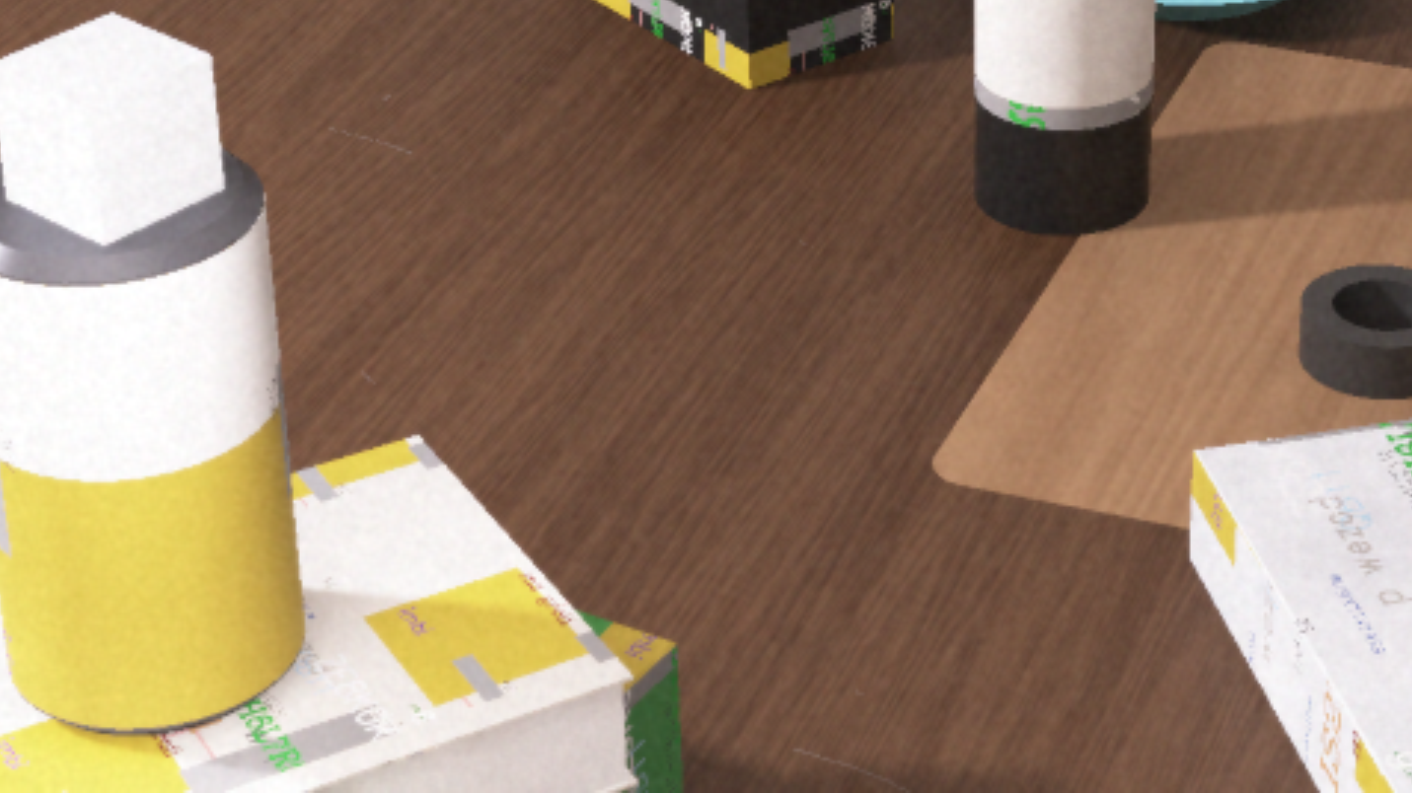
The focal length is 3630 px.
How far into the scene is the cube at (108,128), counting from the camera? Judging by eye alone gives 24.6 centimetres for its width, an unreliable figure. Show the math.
True size: about 4.4 cm
Edges: (2, 142), (213, 114)
Size in pixels = sqrt((213 - 2)^2 + (142 - 114)^2) = 213 px
Distance = focal length * true size / size in pixels = 3630 * 4.4 / 213 = 75.0 cm
